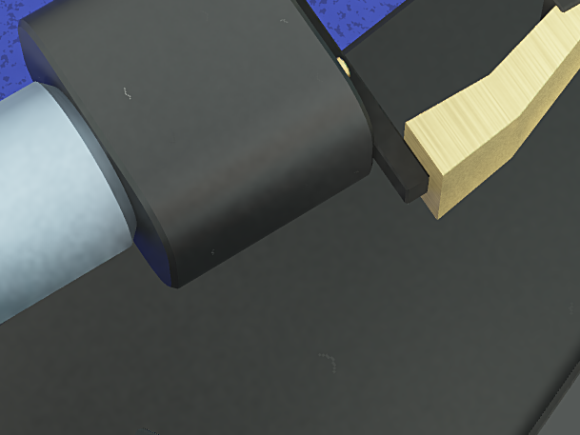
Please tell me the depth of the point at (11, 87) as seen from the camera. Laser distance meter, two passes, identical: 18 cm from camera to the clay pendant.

158.5 cm

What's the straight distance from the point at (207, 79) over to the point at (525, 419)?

22.1 cm

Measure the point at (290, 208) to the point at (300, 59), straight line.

3.4 cm

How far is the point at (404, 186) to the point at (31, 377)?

20.2 cm

